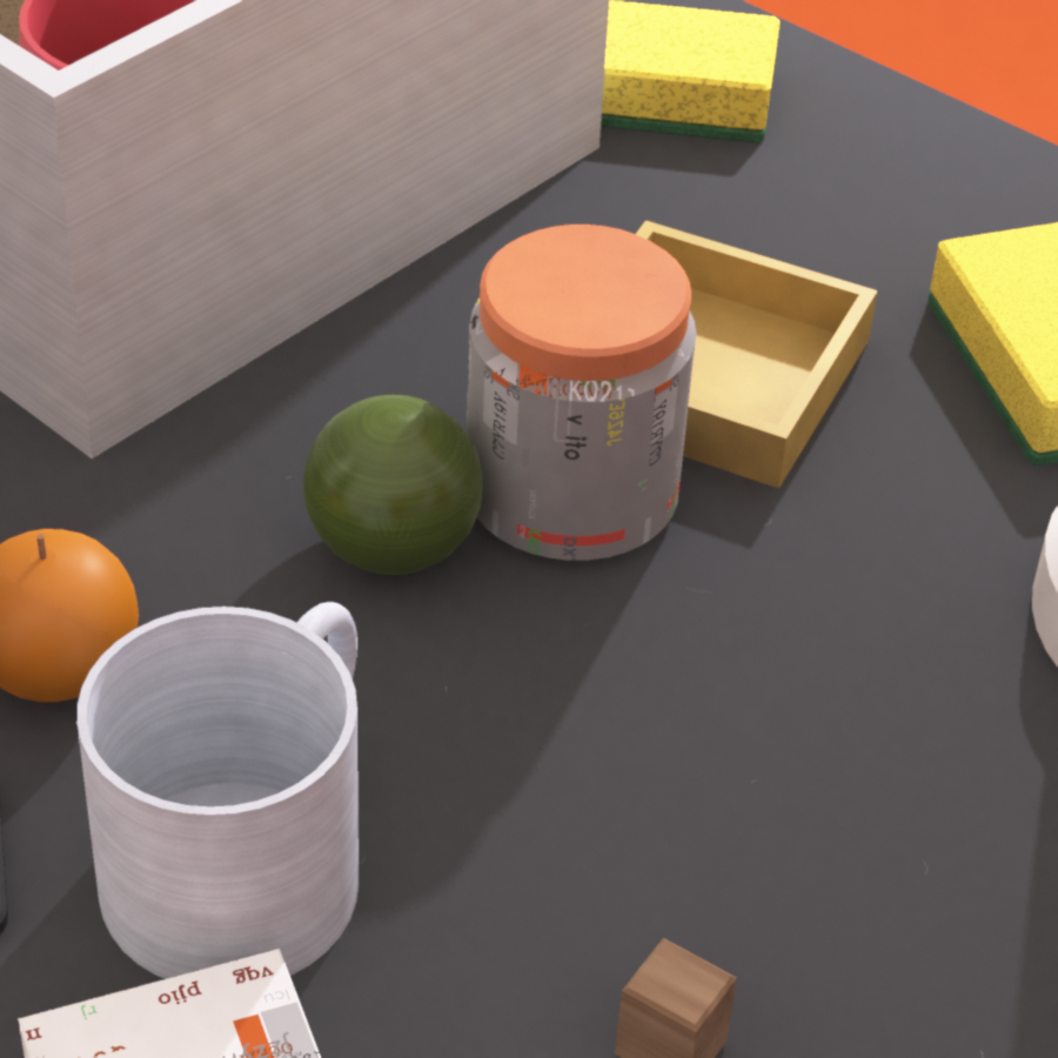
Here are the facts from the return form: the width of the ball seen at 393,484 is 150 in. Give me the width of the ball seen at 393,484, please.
Roughly 2.6 in. The 150 in figure must have the wrong number or unit.

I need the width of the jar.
about 3.2 in

